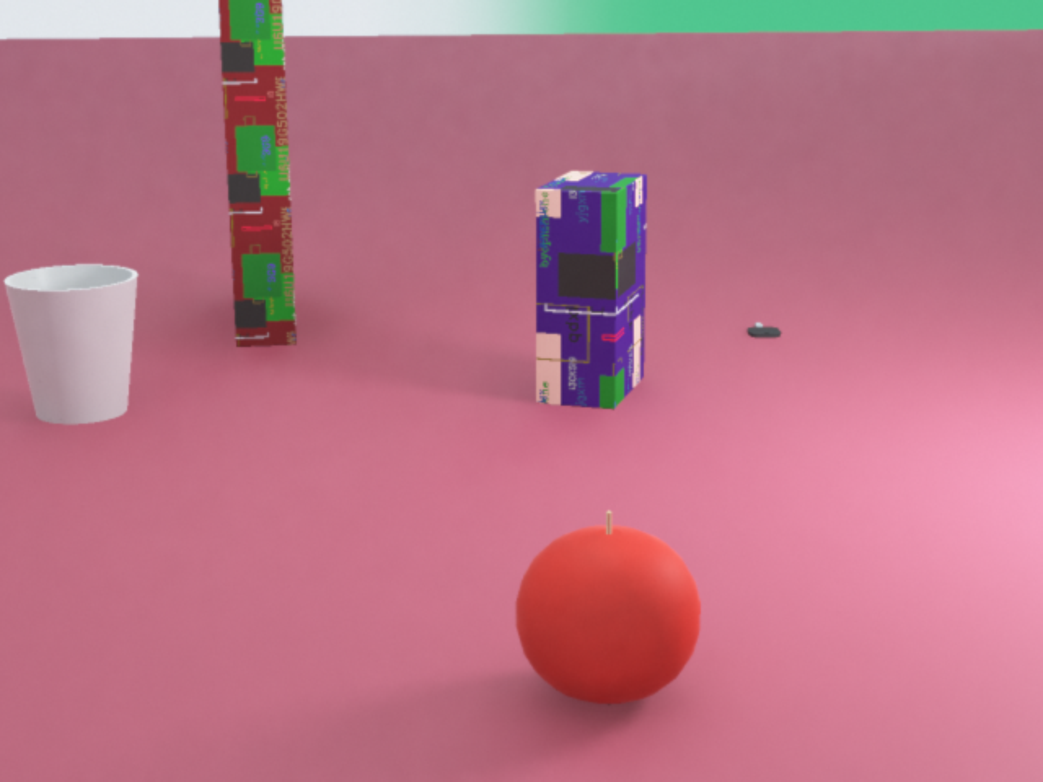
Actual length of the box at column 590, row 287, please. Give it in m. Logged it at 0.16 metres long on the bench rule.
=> 0.16 metres.
